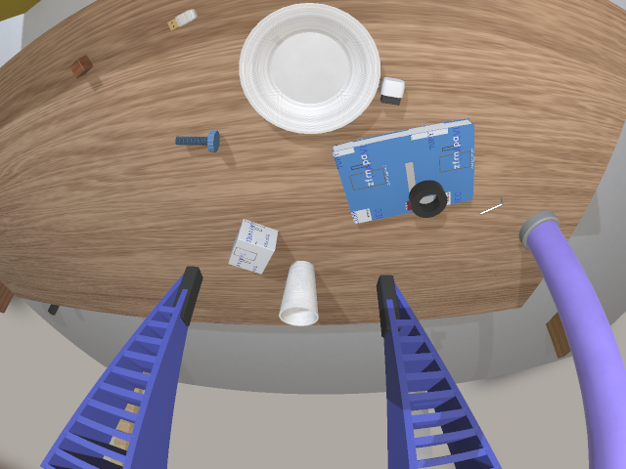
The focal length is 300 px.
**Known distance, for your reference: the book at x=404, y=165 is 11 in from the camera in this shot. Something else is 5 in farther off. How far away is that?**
16 in

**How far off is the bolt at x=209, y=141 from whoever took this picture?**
~10.2 in

